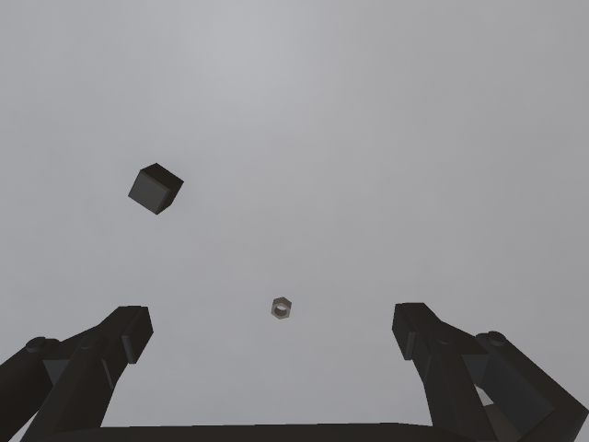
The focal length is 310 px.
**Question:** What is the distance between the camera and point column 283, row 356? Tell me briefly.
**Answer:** 300 millimeters from the camera.

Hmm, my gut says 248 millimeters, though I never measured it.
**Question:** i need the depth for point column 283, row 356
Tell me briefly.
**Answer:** 300 millimeters from the camera.

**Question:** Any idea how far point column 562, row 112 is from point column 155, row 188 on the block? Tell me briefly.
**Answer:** Roughly 266 millimeters in a straight line.

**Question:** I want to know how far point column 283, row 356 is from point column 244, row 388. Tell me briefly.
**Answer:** Looks like 65 millimeters.

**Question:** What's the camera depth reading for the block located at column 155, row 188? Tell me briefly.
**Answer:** 218 millimeters from the camera.

